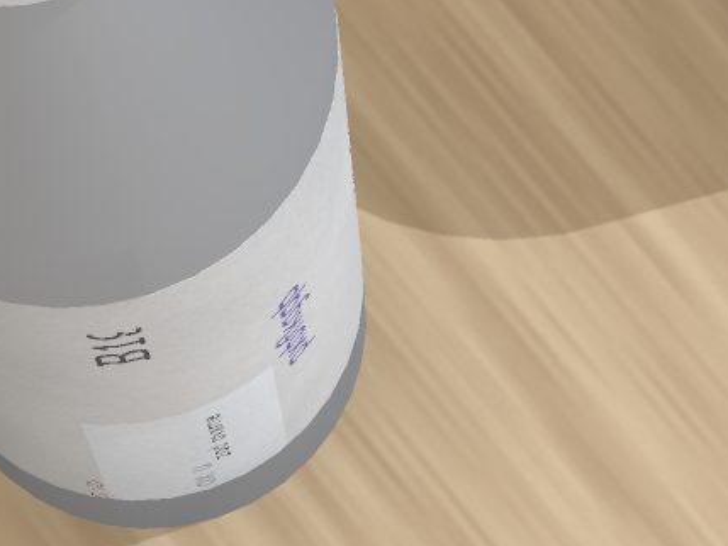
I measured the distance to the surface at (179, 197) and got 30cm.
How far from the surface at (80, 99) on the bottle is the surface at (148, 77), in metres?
Roughly 0.006 m

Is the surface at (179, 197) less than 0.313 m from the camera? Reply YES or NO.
YES

